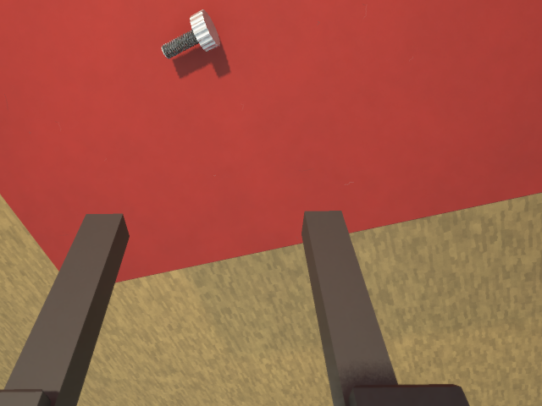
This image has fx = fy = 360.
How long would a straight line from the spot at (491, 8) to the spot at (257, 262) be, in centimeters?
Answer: 128.4 centimeters
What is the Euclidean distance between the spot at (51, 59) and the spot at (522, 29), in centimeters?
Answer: 32.4 centimeters
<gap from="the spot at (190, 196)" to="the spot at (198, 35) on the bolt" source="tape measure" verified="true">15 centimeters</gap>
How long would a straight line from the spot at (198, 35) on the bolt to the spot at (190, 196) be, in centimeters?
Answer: 15 centimeters
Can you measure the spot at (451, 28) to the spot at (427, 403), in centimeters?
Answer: 26.2 centimeters
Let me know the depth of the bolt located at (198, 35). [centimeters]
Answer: 25 centimeters
